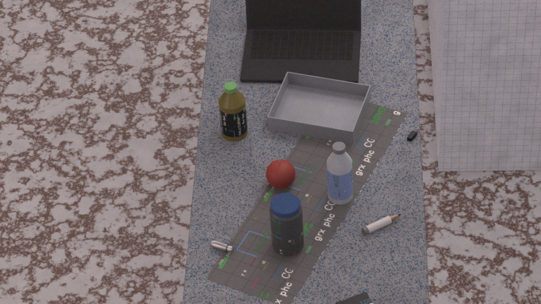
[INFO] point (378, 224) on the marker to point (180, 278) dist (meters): 1.1
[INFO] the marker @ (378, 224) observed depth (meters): 3.6
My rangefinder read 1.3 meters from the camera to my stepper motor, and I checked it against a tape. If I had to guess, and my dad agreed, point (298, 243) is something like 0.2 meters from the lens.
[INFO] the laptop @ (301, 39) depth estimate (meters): 4
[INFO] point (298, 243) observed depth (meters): 3.5
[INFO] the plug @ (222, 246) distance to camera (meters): 3.5
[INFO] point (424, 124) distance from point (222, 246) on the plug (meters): 1.6
